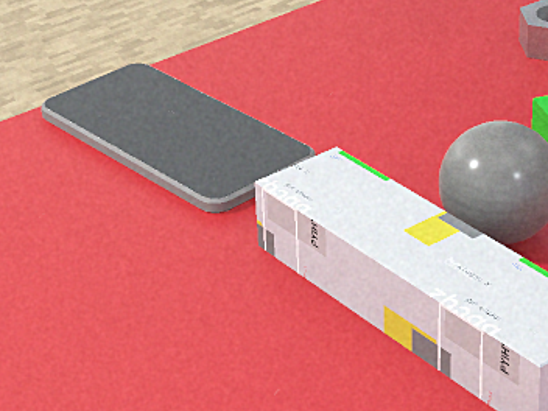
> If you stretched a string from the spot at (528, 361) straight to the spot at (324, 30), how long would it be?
0.376 m
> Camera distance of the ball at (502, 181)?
0.741 m
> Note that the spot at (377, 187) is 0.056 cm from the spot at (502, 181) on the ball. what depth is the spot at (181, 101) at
0.892 m
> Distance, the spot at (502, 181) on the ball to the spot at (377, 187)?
I think there's been a mix-up: it looks like 0.056 m, not 0.056 cm.
